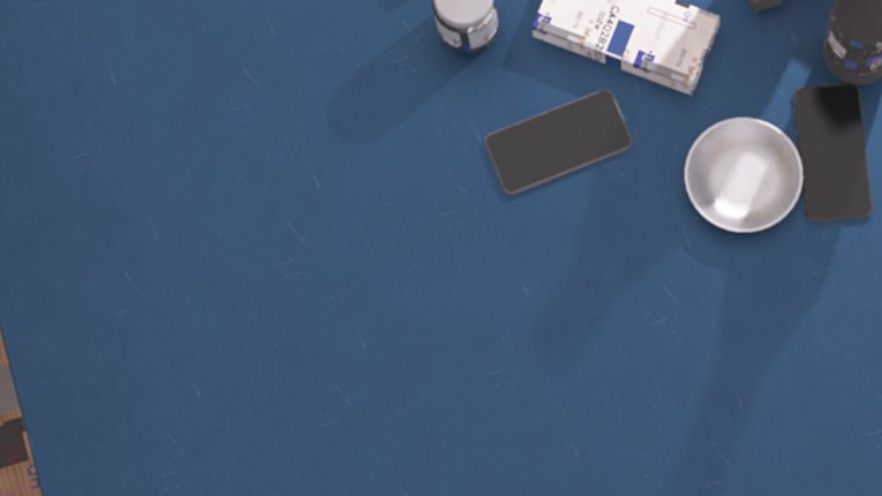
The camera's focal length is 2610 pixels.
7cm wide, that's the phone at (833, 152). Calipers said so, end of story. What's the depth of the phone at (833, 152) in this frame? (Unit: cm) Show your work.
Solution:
Actual size ~ 7.0 cm (your figure)
Edge pixels: (799, 155), (865, 148)
Size in the image = sqrt((865 - 799)**2 + (155 - 148)**2) = 66 px
Distance from the camera = focal length * actual size / size in the image = 2610 * 7.0 / 66 = 276.8 cm
